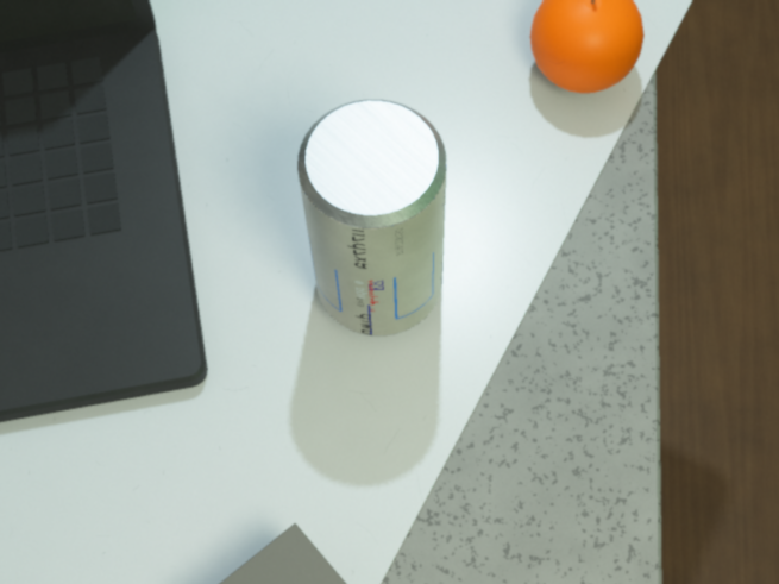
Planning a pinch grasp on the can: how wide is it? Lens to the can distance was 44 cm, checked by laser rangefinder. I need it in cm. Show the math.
Distance from the camera ~ 44.0 cm (as stated)
Opposite edges: (306, 217), (444, 217)
Apparent size = 444 - 306 = 138 px
Focal length ~ 1300 px
Actual size = distance from the camera * apparent size / focal length = 44.0 * 138 / 1300 = 4.7 cm
